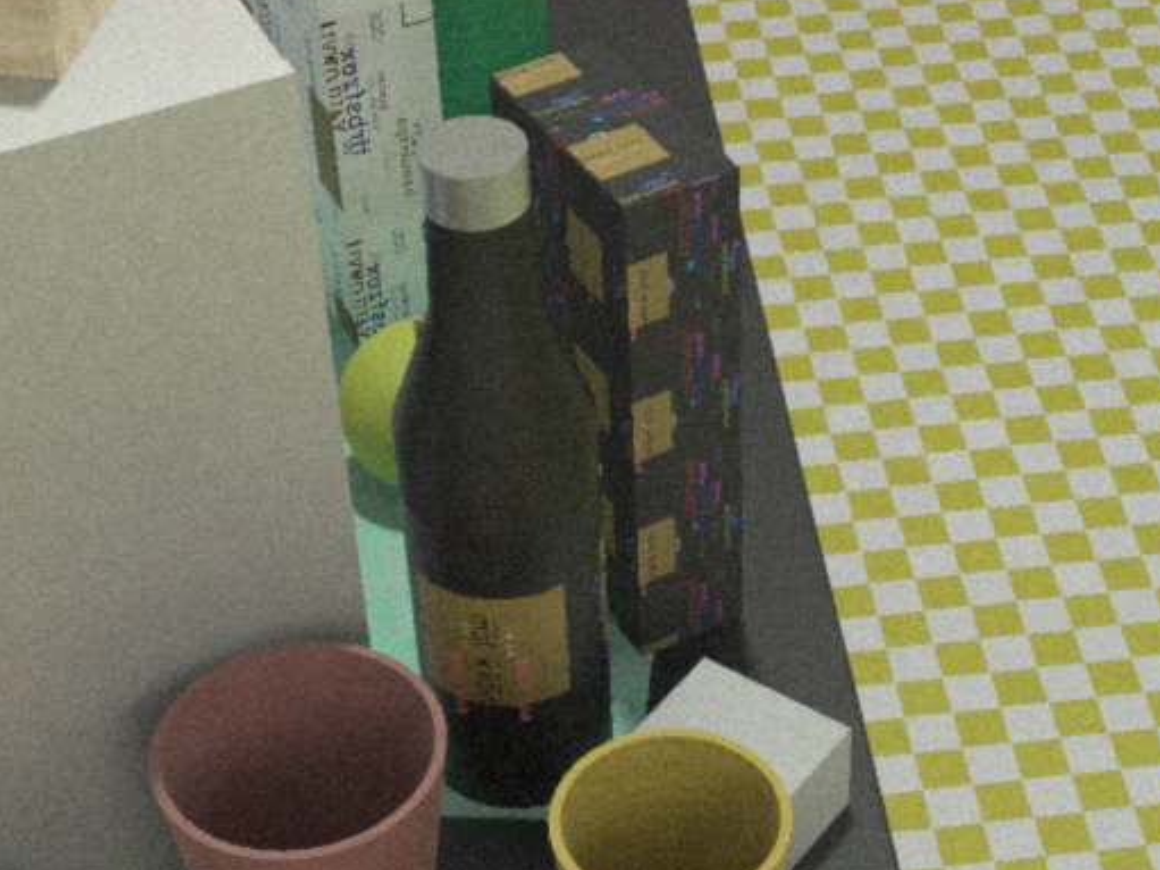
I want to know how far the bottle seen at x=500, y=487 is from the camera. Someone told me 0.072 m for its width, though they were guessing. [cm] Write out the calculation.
Real size ~ 5.8 cm
Endpoints: (396, 469), (598, 455)
Apparent size = sqrt((598 - 396)**2 + (469 - 455)**2) = 202 px
Focal length ~ 2670 px
Distance = focal length * real size / apparent size = 2670 * 5.8 / 202 = 76.7 cm
